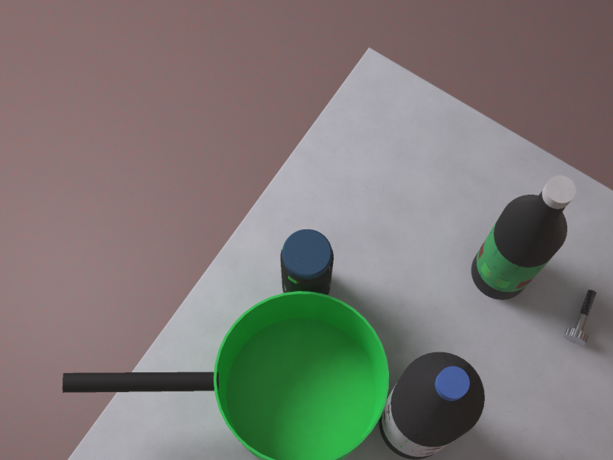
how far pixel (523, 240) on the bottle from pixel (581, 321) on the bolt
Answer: 8.8 inches.
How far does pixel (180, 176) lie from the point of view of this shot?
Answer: 81 inches.
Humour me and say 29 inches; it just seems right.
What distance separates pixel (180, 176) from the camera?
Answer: 81 inches.
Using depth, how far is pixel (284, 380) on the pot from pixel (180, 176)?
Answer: 38.5 inches.
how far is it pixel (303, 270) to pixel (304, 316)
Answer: 5.5 inches.
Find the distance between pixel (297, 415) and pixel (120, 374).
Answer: 9.3 inches.
